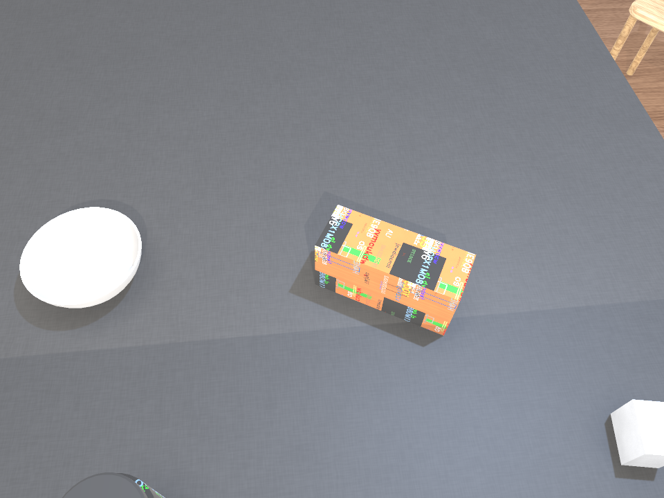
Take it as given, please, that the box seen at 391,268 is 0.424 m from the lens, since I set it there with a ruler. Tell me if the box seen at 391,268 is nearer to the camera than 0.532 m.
Yes.
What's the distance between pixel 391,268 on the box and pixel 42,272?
0.305 m.
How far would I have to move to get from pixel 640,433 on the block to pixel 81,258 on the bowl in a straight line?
0.482 m.
